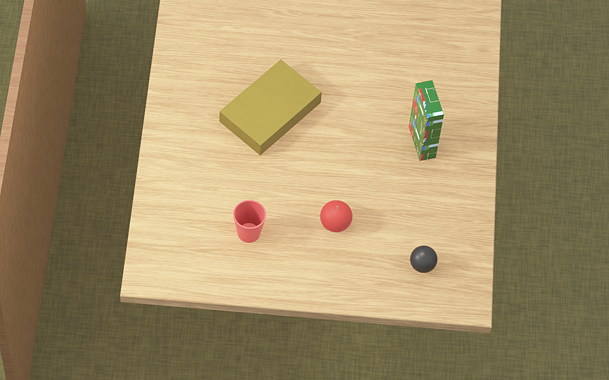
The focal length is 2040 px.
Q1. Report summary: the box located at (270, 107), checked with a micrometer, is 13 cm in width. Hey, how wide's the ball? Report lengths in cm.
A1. 6 cm

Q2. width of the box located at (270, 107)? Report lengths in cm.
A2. 13 cm

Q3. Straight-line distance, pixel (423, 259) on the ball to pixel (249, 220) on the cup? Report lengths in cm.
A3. 37 cm

